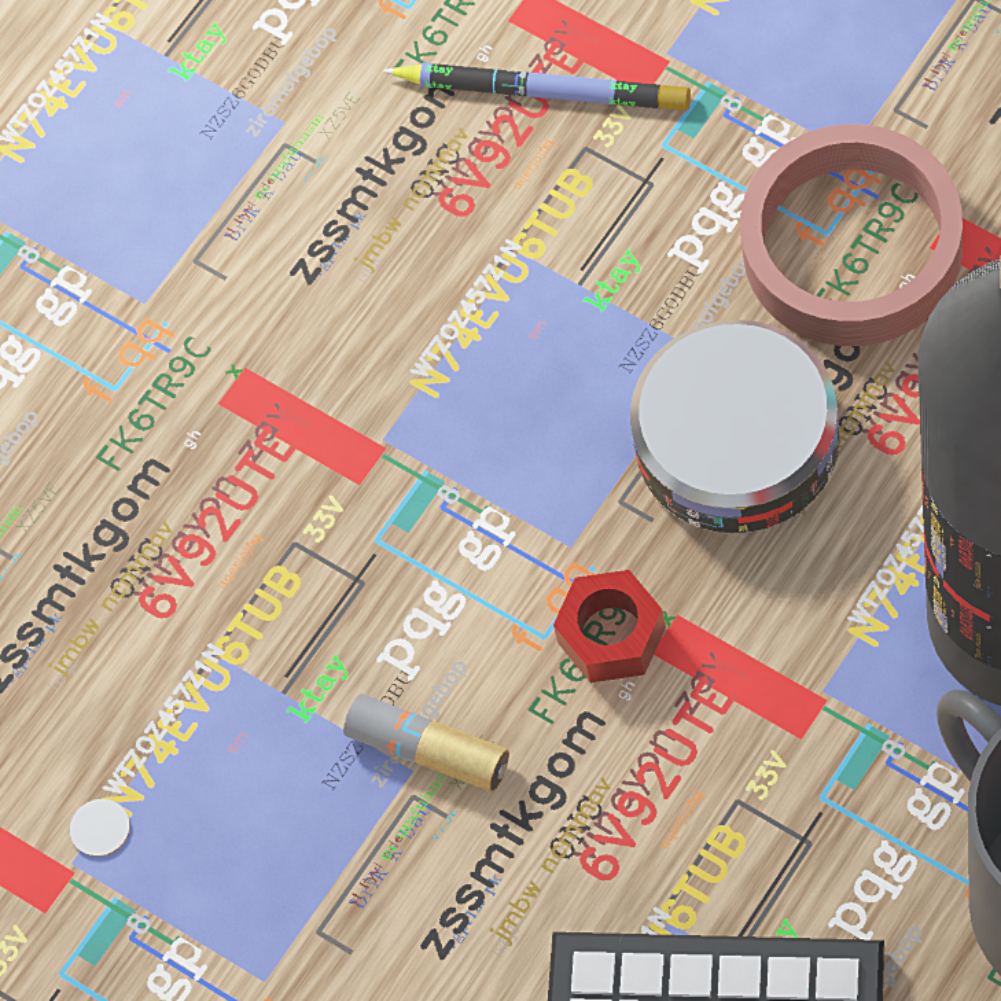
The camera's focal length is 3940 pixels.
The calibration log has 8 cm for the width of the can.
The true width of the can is 8 cm.
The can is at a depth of 152 cm.
